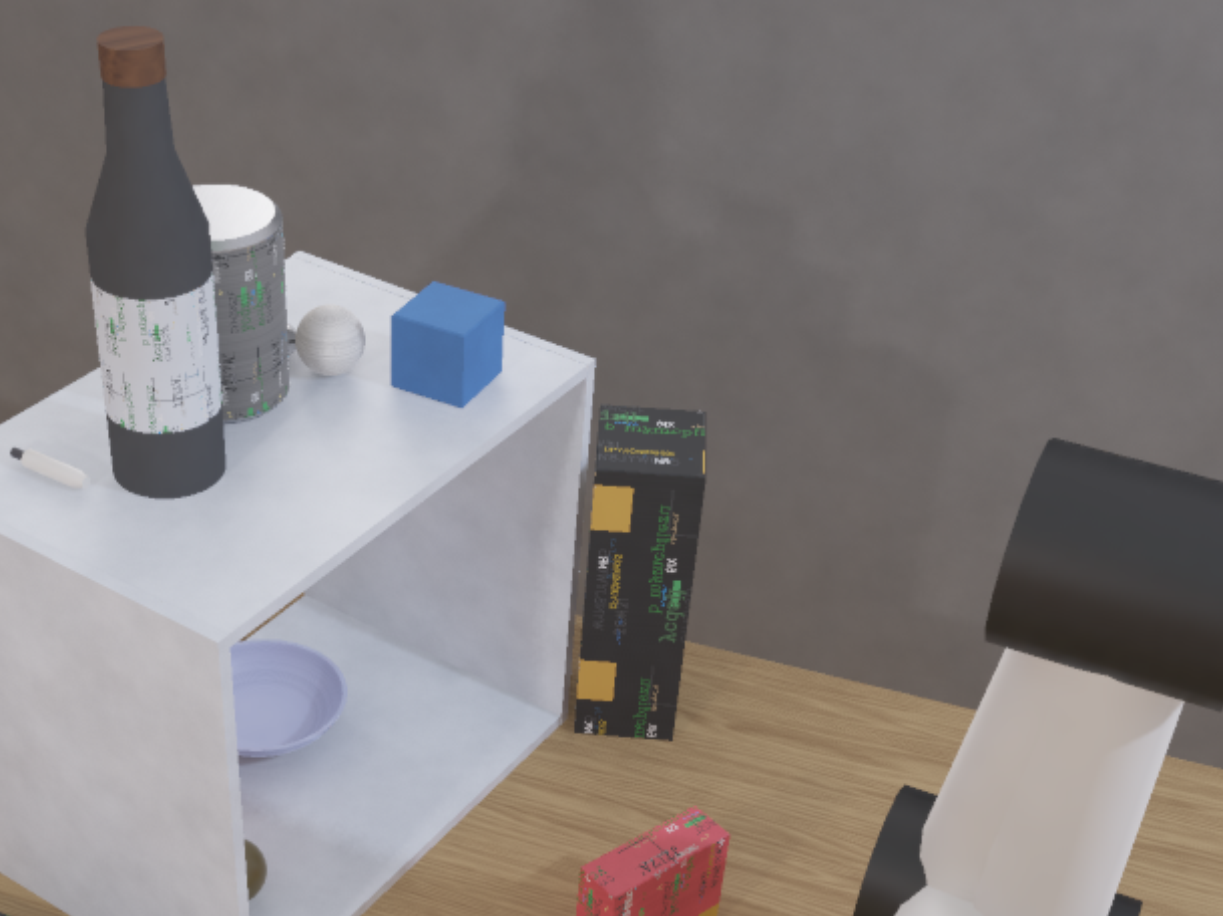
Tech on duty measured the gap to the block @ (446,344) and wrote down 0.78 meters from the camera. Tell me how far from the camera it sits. 0.78 meters.
